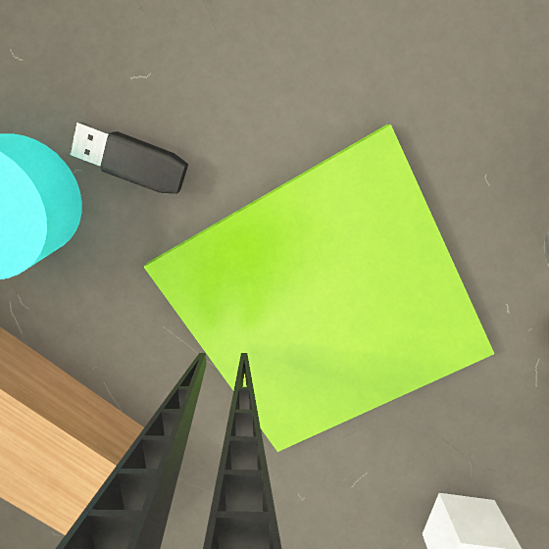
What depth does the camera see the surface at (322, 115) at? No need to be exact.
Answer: 16 centimetres or so.
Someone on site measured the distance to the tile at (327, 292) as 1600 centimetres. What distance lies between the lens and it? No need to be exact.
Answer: That 1600 centimetres doesn't fit this picture. I'd estimate 18 centimetres.
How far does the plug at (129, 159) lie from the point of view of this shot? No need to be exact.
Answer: 15 centimetres from the camera.
